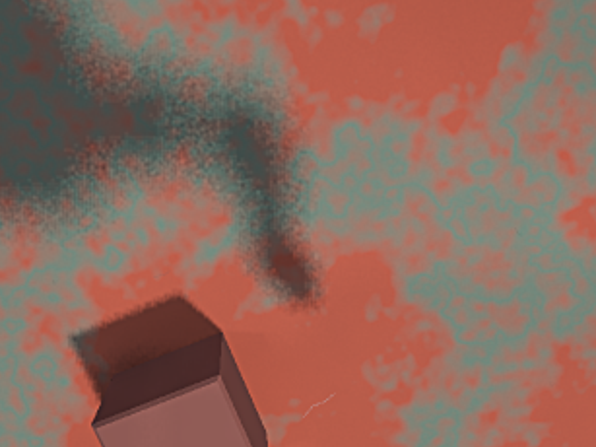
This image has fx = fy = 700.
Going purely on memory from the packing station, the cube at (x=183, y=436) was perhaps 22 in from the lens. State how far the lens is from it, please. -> The distance between the lens and the cube at (x=183, y=436) is 6.6 in.
